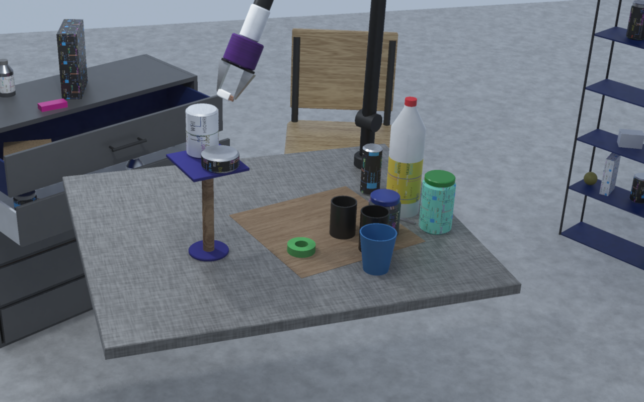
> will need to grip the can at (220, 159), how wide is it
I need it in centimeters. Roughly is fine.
8
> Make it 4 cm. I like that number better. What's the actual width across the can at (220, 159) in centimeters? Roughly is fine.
8
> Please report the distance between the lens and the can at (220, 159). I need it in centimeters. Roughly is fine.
216
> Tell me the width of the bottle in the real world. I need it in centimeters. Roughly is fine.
9
